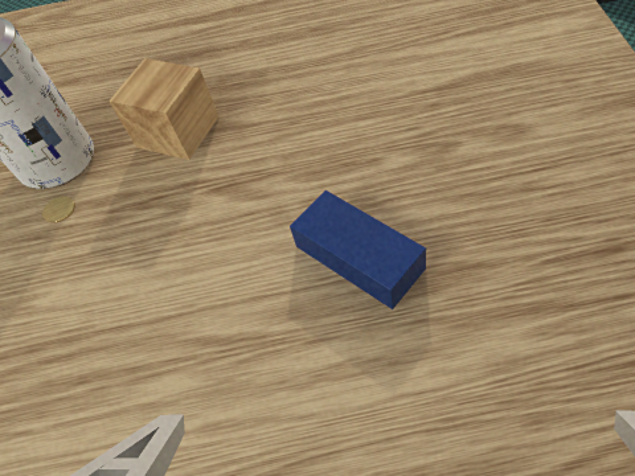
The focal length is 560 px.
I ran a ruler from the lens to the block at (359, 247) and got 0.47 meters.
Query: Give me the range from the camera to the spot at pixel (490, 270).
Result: 0.48 meters
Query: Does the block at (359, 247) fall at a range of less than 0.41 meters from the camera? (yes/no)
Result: no
